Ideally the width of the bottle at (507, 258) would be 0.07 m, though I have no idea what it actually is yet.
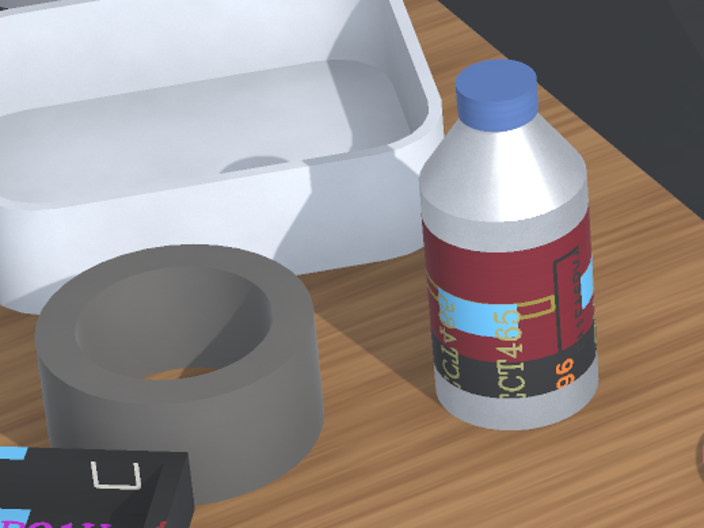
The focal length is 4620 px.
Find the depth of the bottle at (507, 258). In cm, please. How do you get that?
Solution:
Real span ≈ 6.2 cm
Endpoints: (424, 250), (590, 239)
Span in pixels = sqrt((590 - 424)^2 + (250 - 239)^2) = 166 px
Distance = focal length * real span / span in pixels = 4620 * 6.2 / 166 = 172.6 cm
